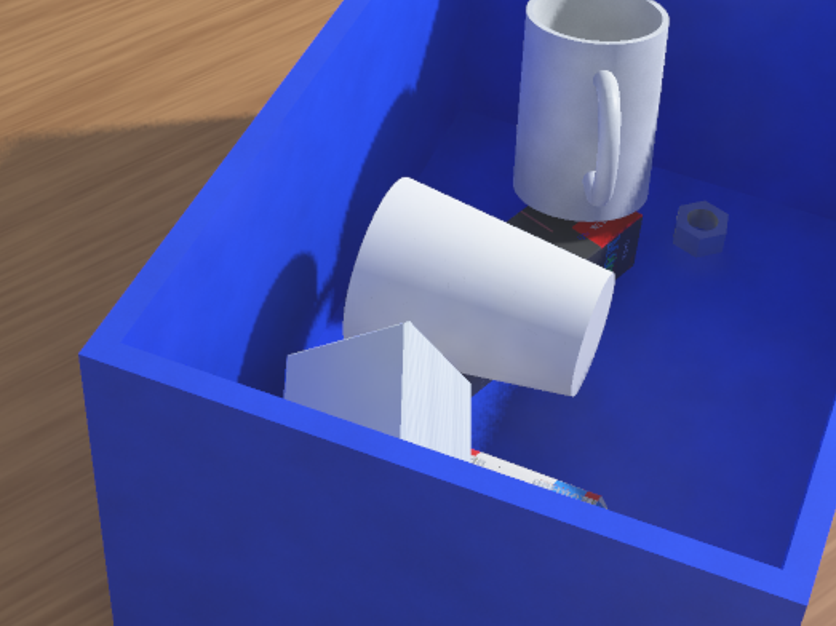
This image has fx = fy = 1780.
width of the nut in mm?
24 mm or so.
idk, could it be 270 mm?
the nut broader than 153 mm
Nope.
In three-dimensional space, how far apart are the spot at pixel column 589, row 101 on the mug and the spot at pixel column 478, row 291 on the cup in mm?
roughly 128 mm
